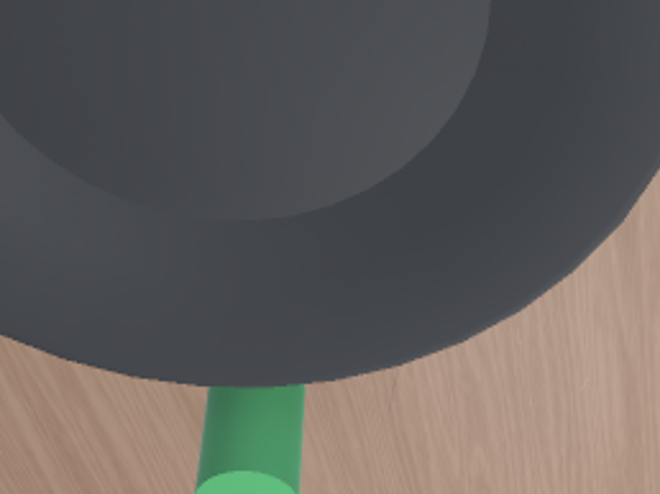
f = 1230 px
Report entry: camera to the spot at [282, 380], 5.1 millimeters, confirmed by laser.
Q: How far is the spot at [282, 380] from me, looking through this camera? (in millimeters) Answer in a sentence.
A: Roughly 384 millimeters. The 5.1 millimeters figure must have the wrong number or unit.
